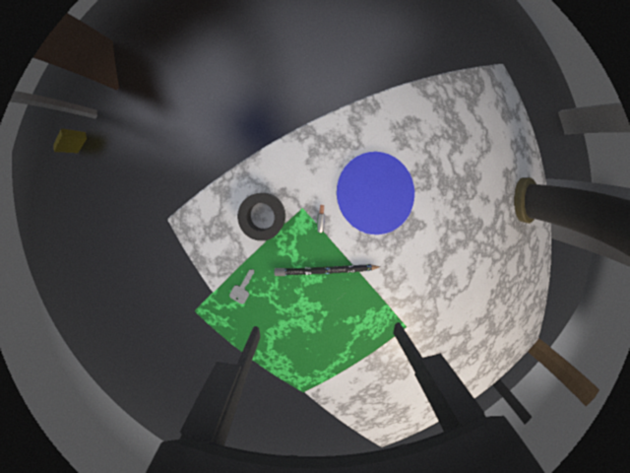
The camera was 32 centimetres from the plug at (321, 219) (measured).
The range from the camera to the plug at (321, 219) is 32 centimetres.
